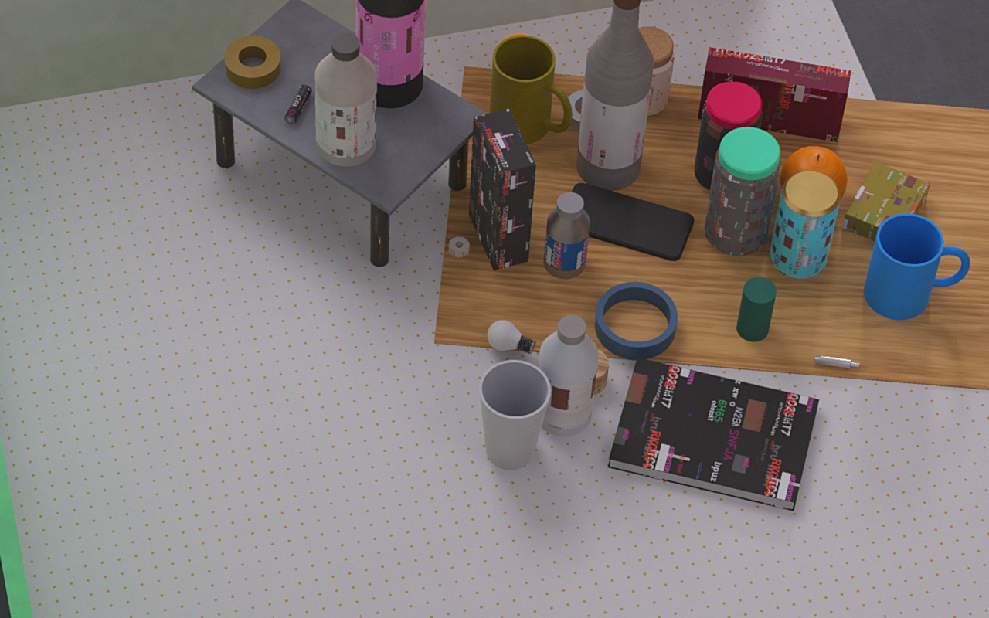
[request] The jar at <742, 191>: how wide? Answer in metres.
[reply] Roughly 0.07 m
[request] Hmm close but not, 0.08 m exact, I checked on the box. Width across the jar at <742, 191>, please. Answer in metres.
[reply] 0.08 m
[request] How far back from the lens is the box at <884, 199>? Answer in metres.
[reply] Roughly 3.55 m
